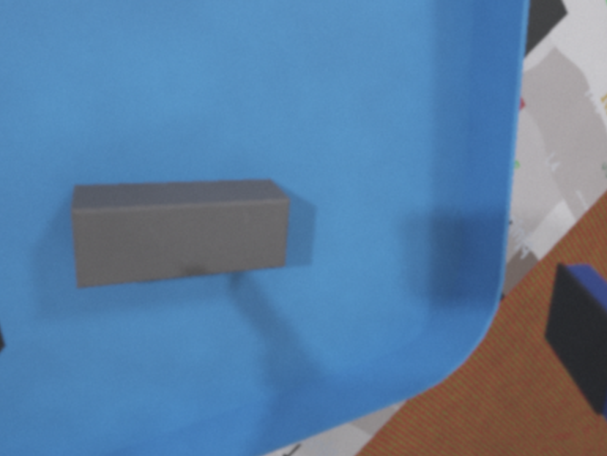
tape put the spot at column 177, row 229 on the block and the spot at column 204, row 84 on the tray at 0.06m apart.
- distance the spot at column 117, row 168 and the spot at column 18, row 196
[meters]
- about 0.04m
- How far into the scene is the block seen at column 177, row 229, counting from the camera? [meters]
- about 0.19m
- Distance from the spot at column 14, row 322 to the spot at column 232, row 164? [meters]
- about 0.11m
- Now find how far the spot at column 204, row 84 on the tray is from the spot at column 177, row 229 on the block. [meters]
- 0.06m
